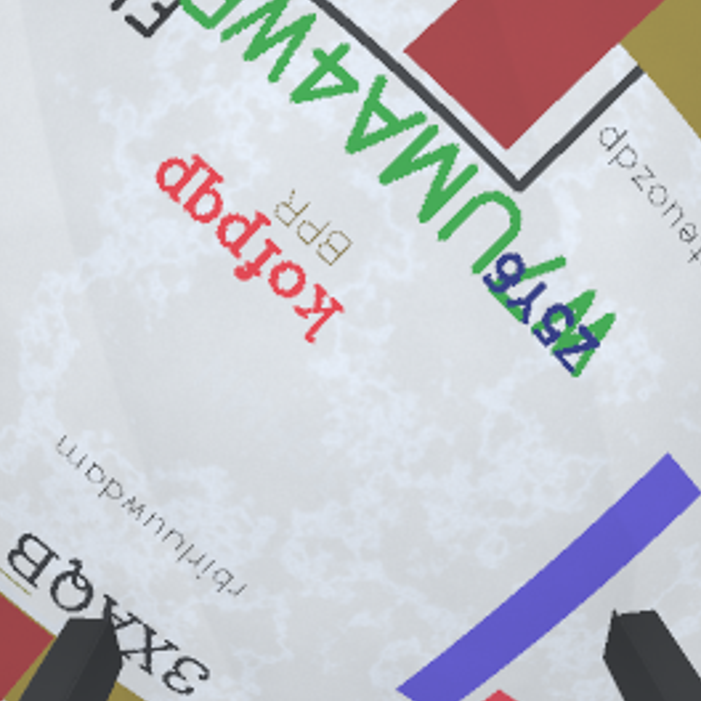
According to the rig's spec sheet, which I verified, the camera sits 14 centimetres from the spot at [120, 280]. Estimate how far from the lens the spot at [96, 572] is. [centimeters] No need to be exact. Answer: 16
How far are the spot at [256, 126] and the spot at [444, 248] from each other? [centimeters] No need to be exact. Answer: 5
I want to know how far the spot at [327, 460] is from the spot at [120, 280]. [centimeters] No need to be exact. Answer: 6
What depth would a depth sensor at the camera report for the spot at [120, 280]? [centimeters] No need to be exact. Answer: 14
